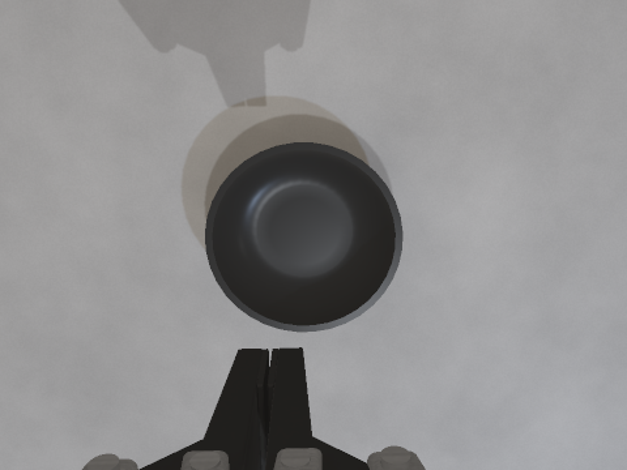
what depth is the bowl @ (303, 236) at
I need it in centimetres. about 25.8 centimeters
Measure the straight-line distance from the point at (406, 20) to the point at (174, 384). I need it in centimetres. about 19.1 centimeters
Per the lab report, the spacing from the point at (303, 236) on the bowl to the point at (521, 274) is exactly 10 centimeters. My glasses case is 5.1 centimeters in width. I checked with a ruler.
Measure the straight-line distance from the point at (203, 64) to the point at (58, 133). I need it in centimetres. about 6.7 centimeters
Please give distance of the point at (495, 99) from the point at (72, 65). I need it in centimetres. about 17.2 centimeters
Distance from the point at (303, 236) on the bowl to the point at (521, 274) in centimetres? 10 centimeters
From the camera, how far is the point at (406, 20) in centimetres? about 23.9 centimeters
